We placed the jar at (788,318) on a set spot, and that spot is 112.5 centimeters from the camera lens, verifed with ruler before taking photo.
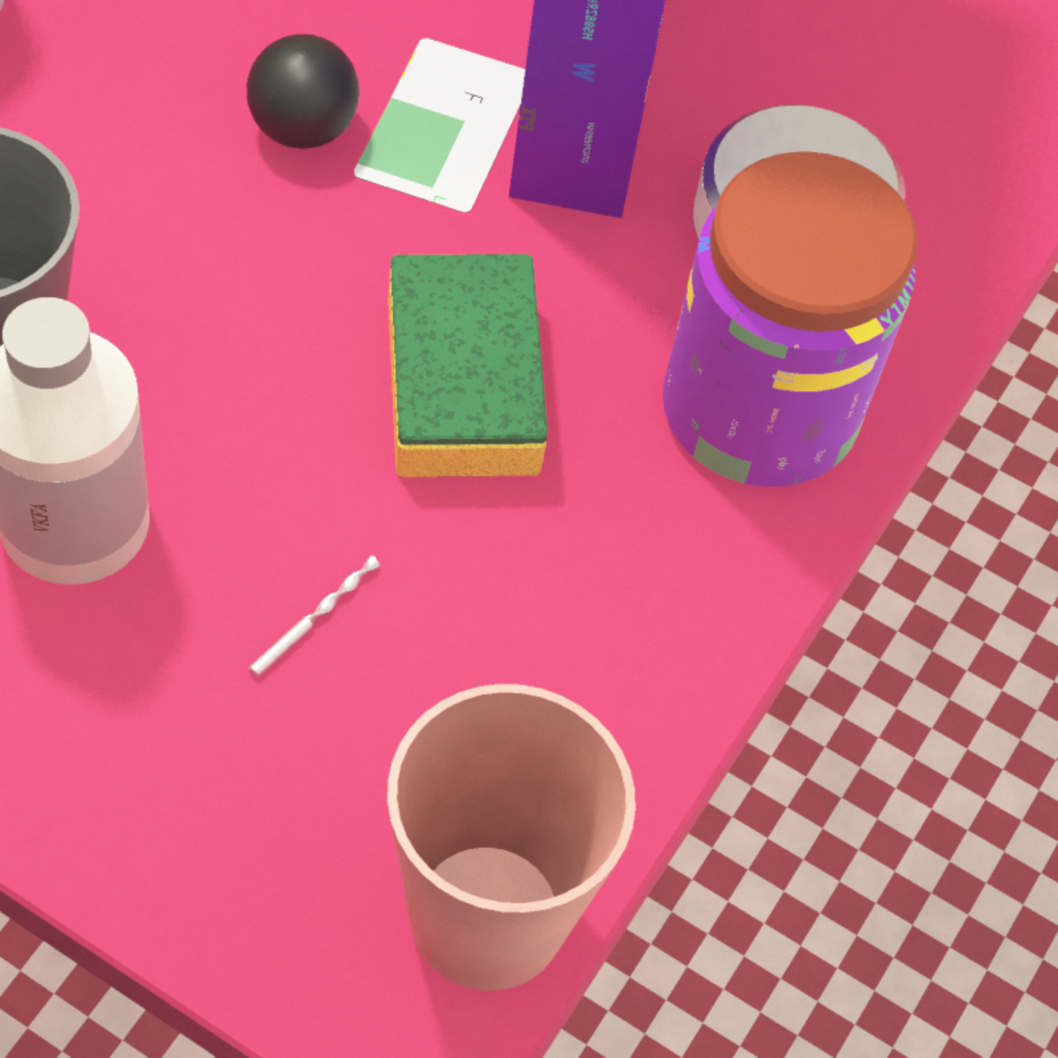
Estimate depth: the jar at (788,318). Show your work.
Depth ≈ 112.5 cm (your figure)
So the depth is 112.5 cm.
